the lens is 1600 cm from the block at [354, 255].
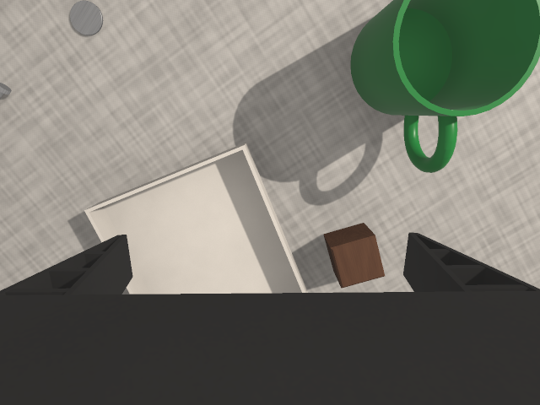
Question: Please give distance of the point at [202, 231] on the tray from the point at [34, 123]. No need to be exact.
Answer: about 15 cm

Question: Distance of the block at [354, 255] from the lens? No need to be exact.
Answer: About 27 cm, going by the photo. Is 1600 cm a typo?

